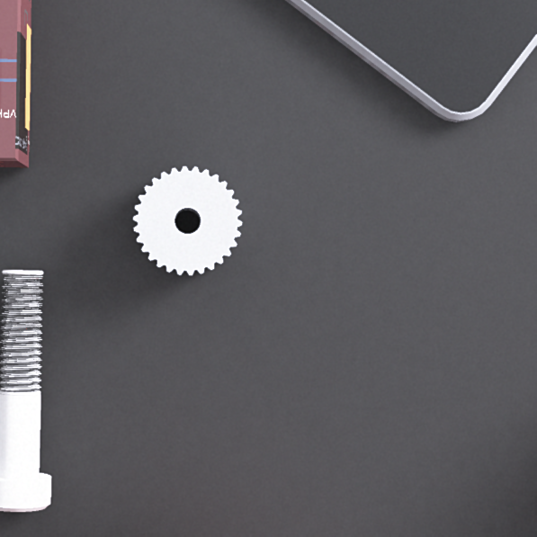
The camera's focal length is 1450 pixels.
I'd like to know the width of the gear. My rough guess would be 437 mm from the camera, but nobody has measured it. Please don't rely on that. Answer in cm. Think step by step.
Depth ≈ 39.4 cm
Edge pixels: (135, 220), (239, 220)
Apparent size = 239 - 135 = 104 px
True size = depth × apparent size / focal length = 39.4 × 104 / 1450 = 2.8 cm
